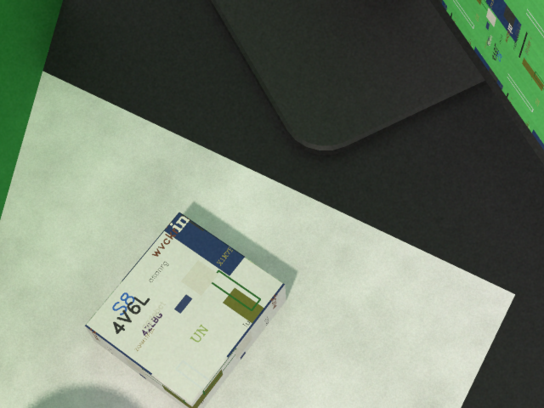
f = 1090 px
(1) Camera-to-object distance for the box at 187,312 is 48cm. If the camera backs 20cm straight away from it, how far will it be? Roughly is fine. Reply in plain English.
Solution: It works out to 68cm.
